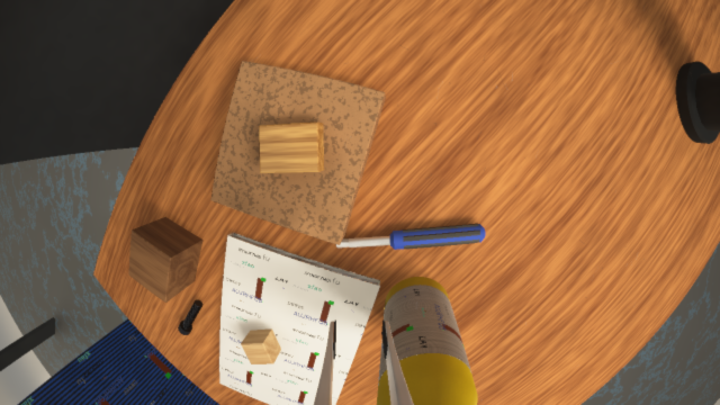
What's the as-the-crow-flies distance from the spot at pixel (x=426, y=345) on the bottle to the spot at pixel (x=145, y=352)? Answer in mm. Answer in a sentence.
The segment joining the spot at pixel (x=426, y=345) on the bottle and the spot at pixel (x=145, y=352) has a length of 724mm.
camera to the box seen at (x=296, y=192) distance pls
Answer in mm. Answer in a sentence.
The box seen at (x=296, y=192) is at a depth of 205mm.
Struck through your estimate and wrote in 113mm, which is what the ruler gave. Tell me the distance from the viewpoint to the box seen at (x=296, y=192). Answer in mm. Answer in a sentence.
Measured from the camera, the box seen at (x=296, y=192) is 113mm away.
